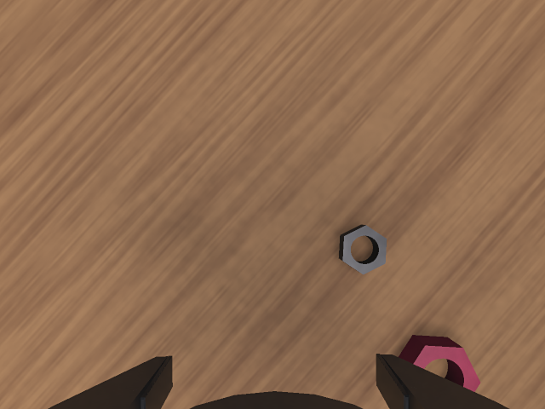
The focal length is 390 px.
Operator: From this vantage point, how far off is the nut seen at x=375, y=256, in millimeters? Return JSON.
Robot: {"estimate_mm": 240}
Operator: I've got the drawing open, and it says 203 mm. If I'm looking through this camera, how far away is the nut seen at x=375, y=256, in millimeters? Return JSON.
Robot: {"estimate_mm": 203}
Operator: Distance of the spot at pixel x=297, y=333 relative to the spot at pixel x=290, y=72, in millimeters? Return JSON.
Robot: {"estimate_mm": 140}
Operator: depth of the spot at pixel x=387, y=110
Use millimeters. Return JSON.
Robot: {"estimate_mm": 213}
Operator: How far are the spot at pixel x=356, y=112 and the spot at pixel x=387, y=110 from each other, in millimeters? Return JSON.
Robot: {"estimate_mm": 17}
